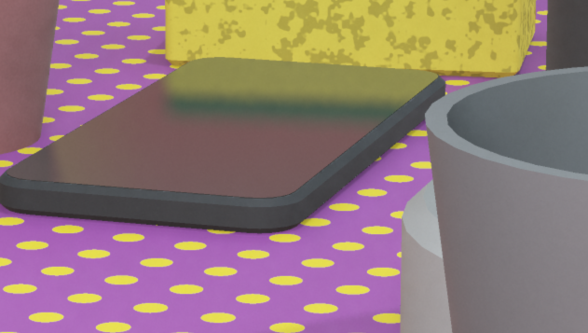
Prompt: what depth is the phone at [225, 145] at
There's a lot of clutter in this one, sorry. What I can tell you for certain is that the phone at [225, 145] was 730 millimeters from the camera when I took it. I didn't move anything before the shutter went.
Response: 730 millimeters

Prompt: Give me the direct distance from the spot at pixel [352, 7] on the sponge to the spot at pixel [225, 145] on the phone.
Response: approx. 130 millimeters

